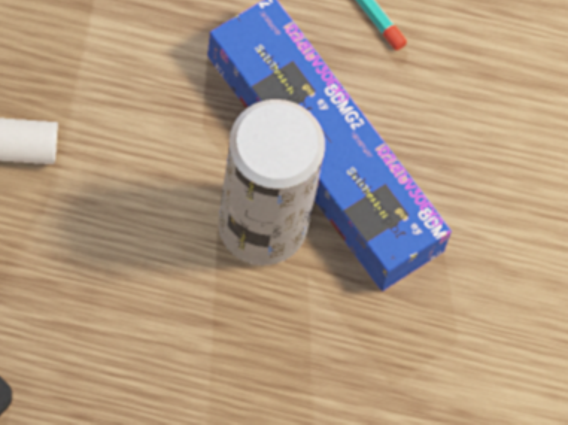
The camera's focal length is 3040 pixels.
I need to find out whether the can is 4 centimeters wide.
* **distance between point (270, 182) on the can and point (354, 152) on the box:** 12 centimeters
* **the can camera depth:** 168 centimeters
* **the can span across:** 5 centimeters
